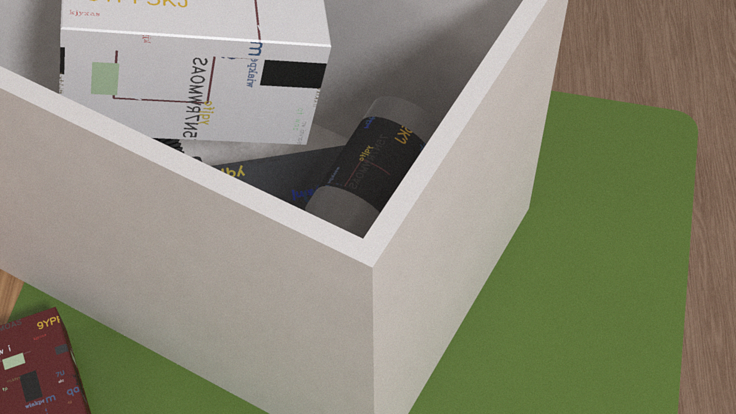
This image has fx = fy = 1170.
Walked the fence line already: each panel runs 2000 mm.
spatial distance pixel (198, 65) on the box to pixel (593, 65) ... 1502 mm
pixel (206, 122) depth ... 615 mm
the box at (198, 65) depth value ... 582 mm
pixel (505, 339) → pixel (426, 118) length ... 151 mm
